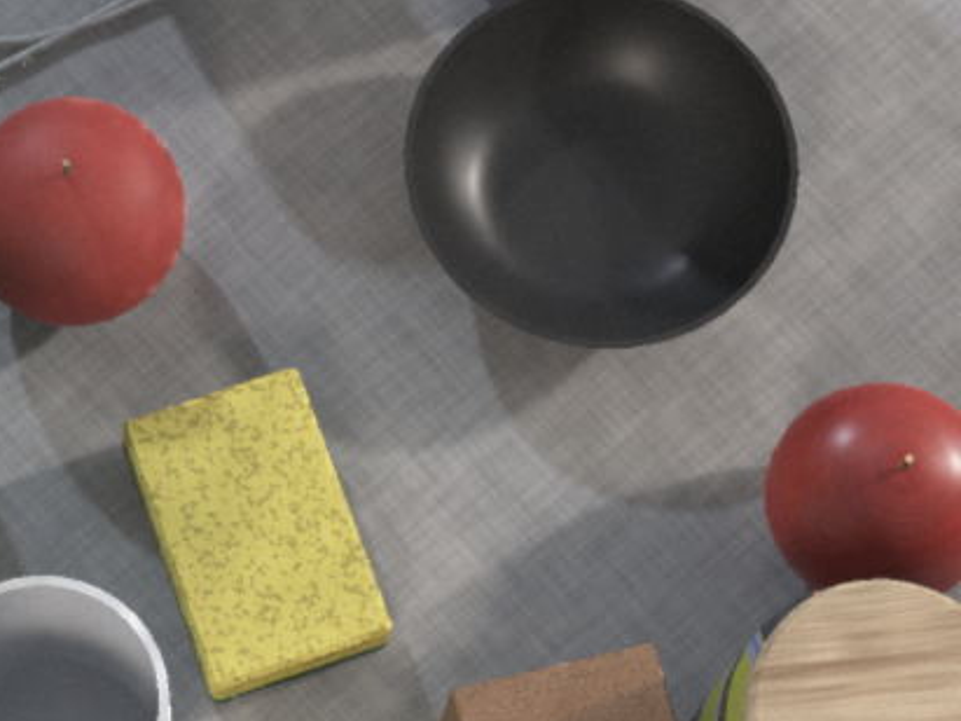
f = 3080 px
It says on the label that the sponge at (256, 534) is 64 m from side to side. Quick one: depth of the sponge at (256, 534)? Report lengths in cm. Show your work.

64 m can't be right, so I'll go by the picture.
Physical span ≈ 6.4 cm
Opposite edges: (166, 565), (345, 503)
Apparent span = √((345 − 166)² + (565 − 503)²) = 189 px
Distance = focal length × physical span / apparent span = 3080 × 6.4 / 189 = 104.3 cm
